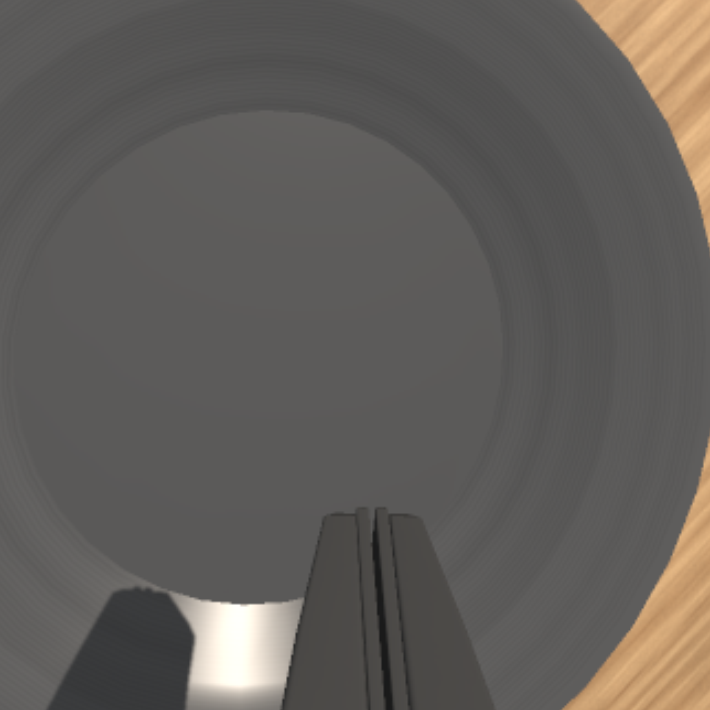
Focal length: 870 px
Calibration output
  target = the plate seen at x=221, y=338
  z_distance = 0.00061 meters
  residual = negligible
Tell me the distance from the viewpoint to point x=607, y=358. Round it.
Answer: 0.18 meters.
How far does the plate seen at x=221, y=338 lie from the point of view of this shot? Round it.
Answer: It looks closer to 0.17 meters, so I'd double-check that 0.00061 meters.
